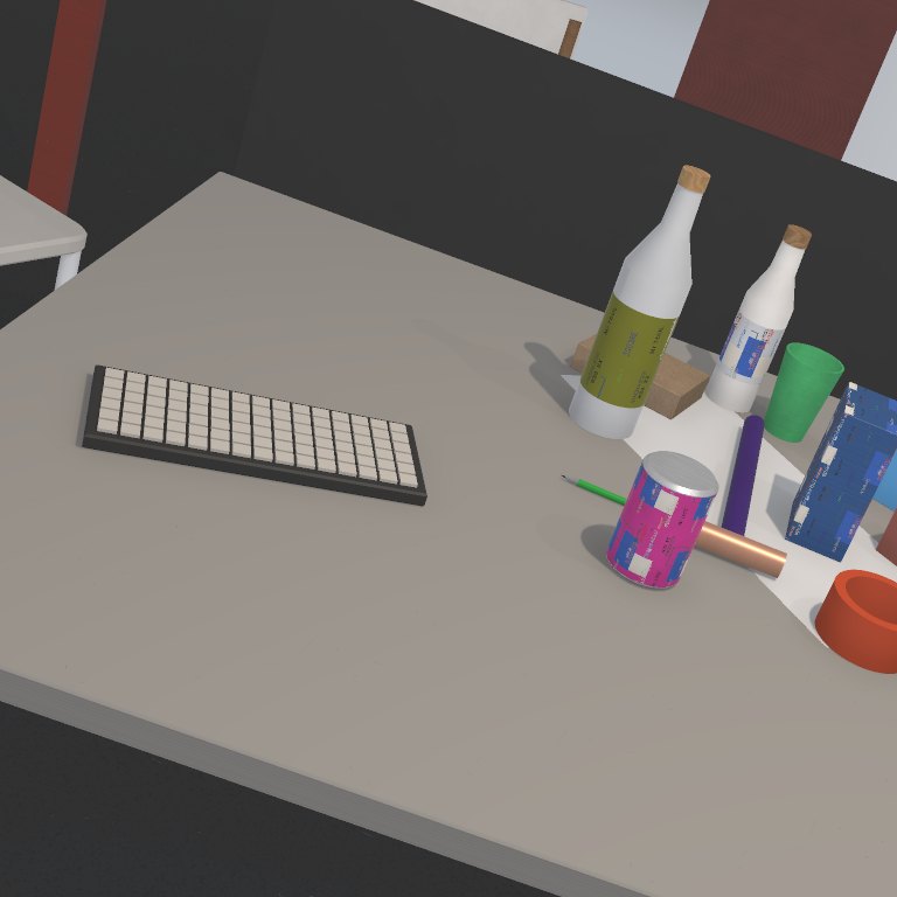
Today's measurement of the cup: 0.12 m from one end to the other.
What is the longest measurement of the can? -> around 0.13 m
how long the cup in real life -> 0.12 m
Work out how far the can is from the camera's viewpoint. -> around 1.34 m
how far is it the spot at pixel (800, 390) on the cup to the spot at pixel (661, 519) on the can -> around 0.47 m
